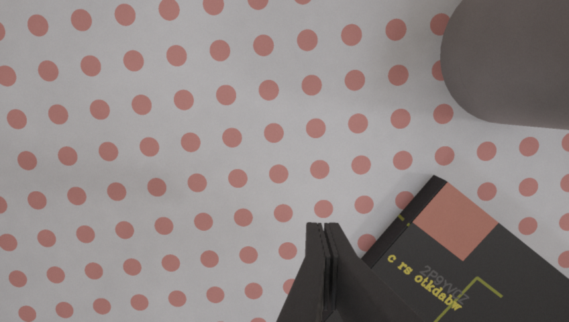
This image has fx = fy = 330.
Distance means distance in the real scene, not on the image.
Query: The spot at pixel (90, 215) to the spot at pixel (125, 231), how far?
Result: about 0.024 meters
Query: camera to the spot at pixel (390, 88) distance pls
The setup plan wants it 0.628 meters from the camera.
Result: about 0.196 meters
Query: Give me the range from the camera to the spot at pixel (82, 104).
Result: about 0.199 meters
